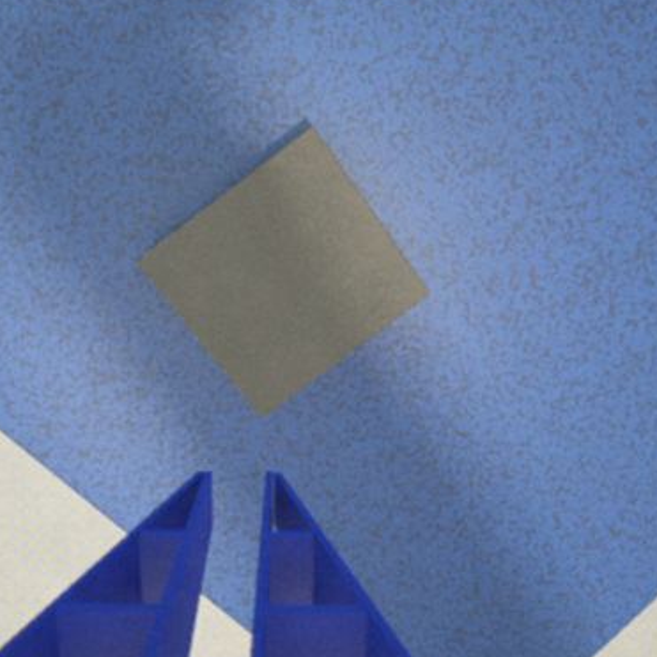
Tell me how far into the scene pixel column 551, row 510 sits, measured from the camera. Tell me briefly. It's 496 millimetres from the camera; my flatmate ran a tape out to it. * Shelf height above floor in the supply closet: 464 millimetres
The z-distance from the camera to pixel column 551, row 510 is 496 millimetres.
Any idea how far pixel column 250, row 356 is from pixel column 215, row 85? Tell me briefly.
Straight-line distance, pixel column 250, row 356 to pixel column 215, row 85: 175 millimetres.
